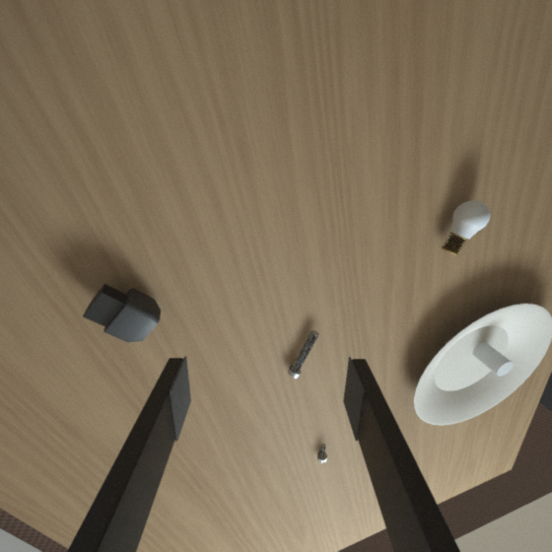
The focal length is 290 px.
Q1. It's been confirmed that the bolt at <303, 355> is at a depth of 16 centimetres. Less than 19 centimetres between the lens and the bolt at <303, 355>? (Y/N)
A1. Y.

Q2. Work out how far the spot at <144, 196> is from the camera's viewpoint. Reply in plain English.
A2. It's 10.8 centimetres away.

